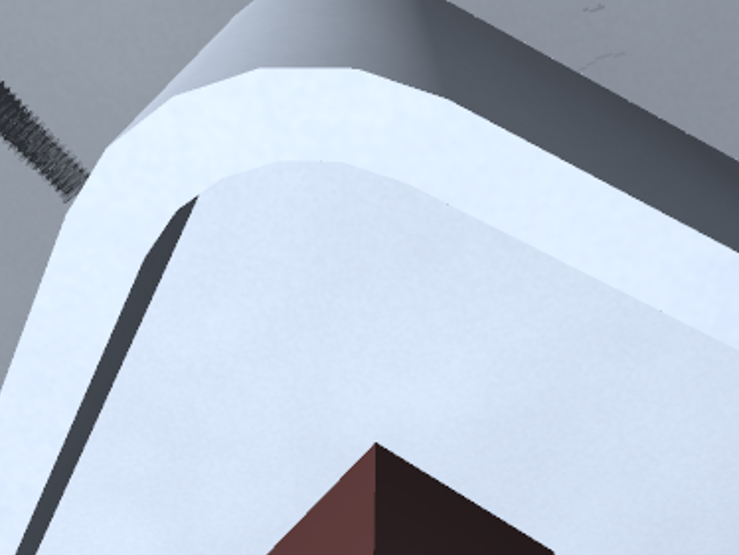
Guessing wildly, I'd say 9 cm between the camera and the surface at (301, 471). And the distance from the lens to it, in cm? 11 cm
